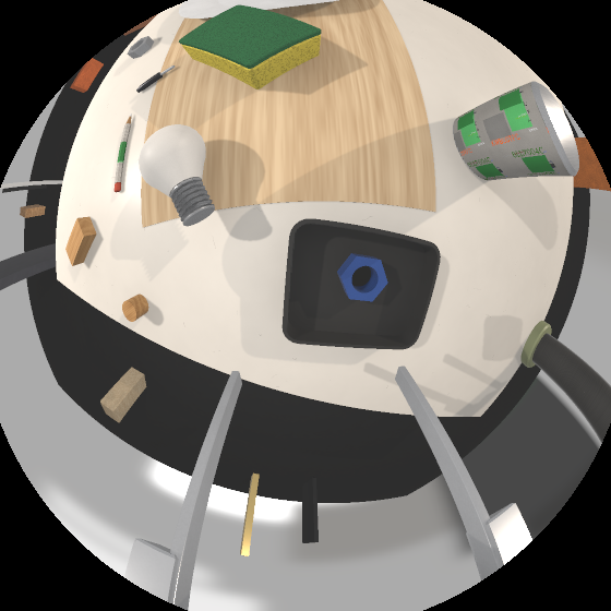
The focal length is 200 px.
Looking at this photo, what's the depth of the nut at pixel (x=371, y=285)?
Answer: 15.1 centimeters
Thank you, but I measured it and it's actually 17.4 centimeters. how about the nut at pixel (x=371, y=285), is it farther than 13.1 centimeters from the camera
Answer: yes
